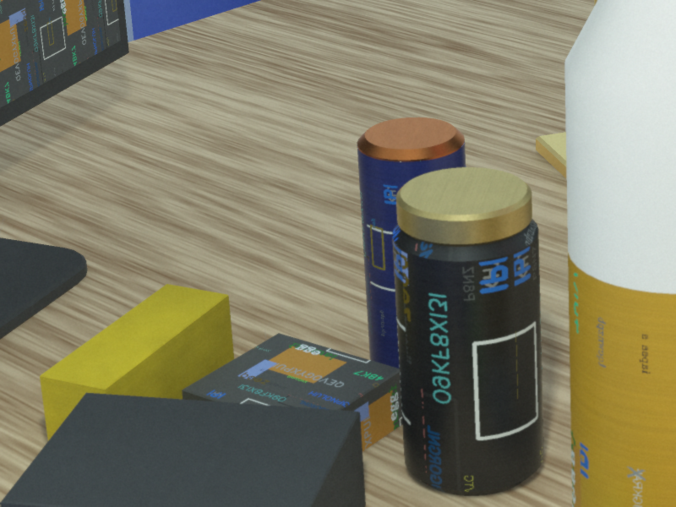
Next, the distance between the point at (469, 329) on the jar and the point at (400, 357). 4.8 cm
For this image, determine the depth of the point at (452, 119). 142.8 cm
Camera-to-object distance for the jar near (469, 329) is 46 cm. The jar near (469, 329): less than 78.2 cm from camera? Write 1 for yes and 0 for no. 1
